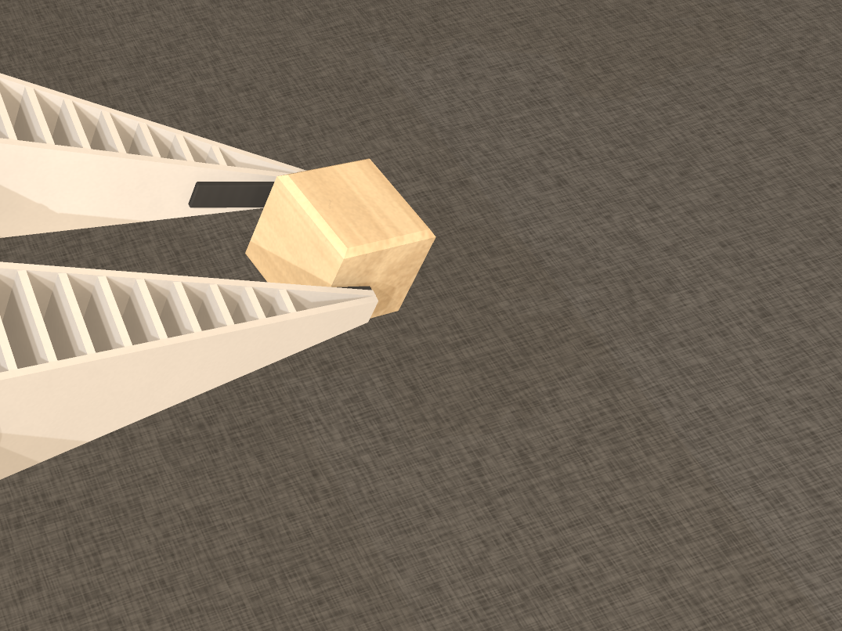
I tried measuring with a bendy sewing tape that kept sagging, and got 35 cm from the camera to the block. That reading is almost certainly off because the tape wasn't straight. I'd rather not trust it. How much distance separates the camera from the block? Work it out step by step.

Real size ≈ 3.4 cm
Opposite edges: (267, 199), (421, 262)
Size in pixels = √((421 - 267)² + (262 - 199)²) = 166 px
Focal length ≈ 1670 px
Depth = focal length × real size / size in pixels = 1670 × 3.4 / 166 = 34.2 cm
